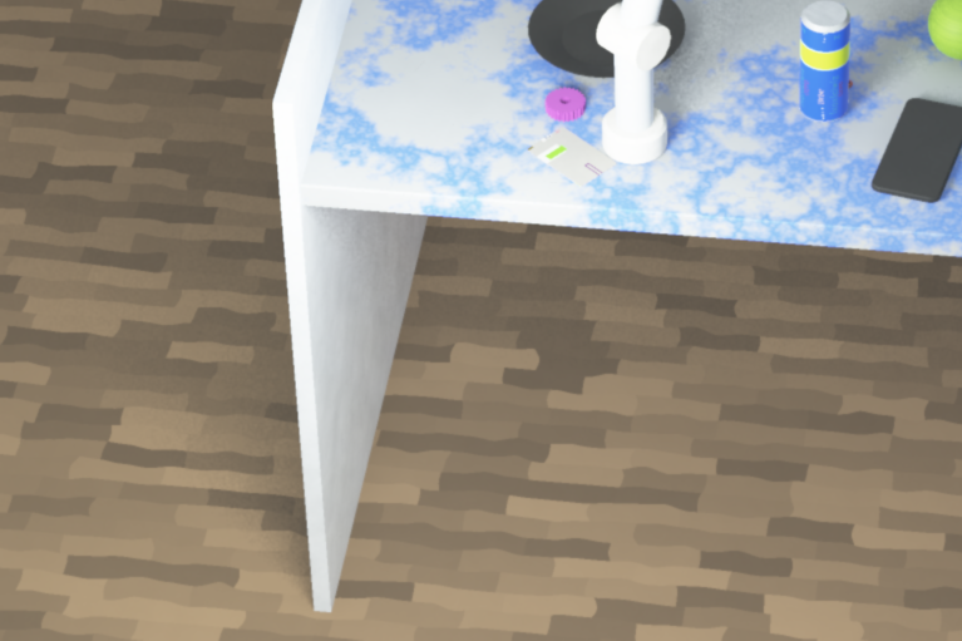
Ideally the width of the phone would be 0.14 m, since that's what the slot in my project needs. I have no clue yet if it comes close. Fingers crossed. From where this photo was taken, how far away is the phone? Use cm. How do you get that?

Actual span ≈ 7.6 cm
Opposite edges: (891, 136), (954, 163)
Span in pixels = sqrt((954 - 891)^2 + (163 - 136)^2) = 69 px
Focal length ≈ 4510 px
Distance from the camera = focal length * actual span / span in pixels = 4510 * 7.6 / 69 = 496.8 cm
